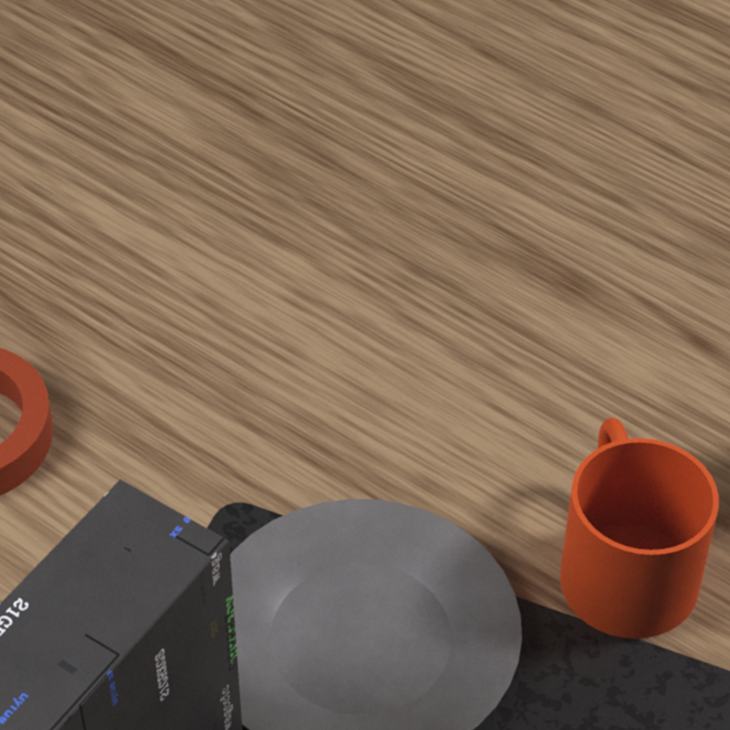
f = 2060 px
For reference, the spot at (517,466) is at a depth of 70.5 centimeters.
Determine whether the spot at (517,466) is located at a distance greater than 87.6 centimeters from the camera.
no
